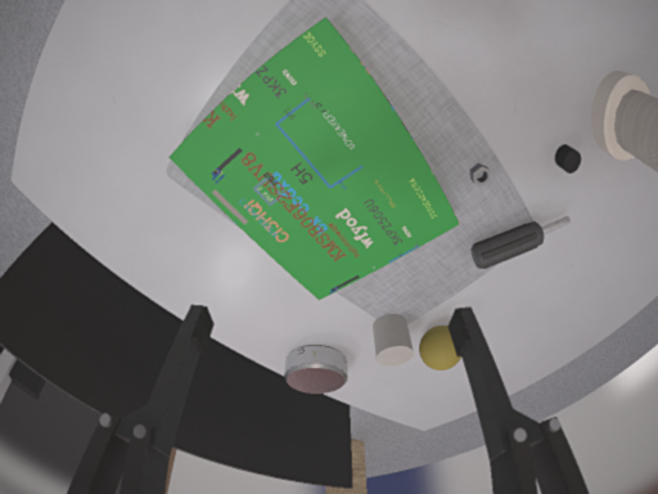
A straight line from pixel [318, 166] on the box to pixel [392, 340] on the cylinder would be 201 mm long.
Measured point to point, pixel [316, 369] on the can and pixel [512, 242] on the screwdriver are 264 mm apart.
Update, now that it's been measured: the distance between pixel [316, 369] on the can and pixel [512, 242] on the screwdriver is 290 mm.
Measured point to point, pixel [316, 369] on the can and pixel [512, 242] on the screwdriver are 290 mm apart.
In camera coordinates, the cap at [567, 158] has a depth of 220 mm.
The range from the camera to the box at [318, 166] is 224 mm.
